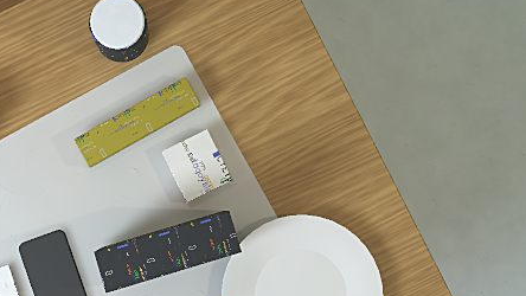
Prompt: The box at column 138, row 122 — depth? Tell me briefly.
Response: 1.54 m.

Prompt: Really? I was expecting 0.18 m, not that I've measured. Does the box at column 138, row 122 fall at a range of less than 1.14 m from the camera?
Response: No

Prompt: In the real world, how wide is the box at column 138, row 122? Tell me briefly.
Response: Somewhere near 0.05 m.

